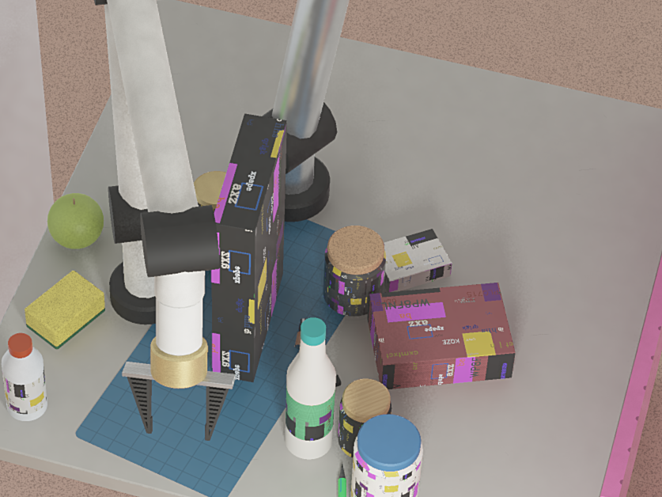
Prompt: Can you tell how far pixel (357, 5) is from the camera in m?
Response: 4.34

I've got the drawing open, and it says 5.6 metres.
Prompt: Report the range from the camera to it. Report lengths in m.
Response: 5.6

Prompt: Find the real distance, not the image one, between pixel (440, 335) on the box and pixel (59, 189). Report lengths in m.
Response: 1.57

